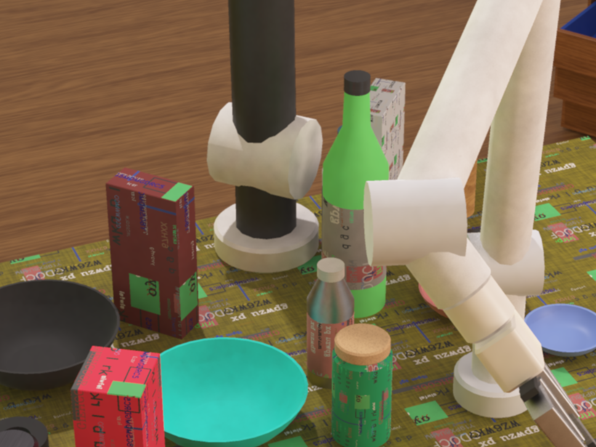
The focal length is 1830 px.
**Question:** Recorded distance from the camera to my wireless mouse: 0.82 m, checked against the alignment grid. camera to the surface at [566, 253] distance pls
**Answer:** About 2.28 m

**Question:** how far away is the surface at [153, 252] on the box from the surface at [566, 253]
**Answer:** About 0.54 m

